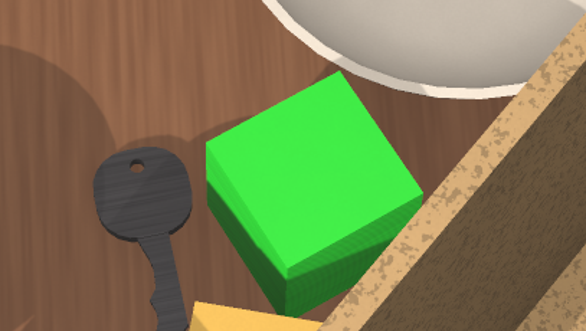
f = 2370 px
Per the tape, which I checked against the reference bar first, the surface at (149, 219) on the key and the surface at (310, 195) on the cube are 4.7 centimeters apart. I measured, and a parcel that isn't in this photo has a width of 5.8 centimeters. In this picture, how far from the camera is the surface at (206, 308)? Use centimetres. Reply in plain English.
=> It's 48.6 centimetres away.
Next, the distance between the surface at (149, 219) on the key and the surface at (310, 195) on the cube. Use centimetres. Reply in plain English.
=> 4.7 centimetres
